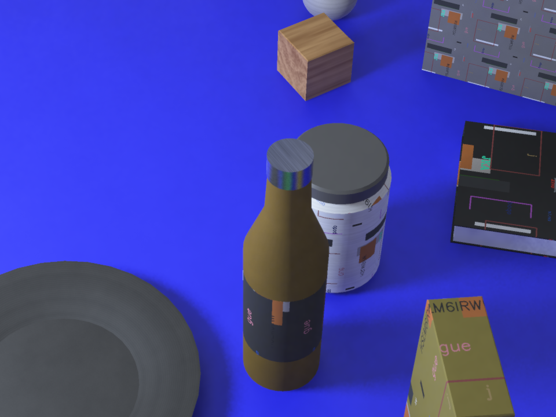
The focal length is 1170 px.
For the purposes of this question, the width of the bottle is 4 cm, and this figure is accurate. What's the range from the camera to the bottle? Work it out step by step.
Physical size = 4.0 cm (from the question)
Opposite edges: (243, 263), (327, 265)
Apparent size = sqrt((327 - 243)^2 + (265 - 263)^2) = 84 px
Distance = focal length * physical size / apparent size = 1170 * 4.0 / 84 = 55.7 cm
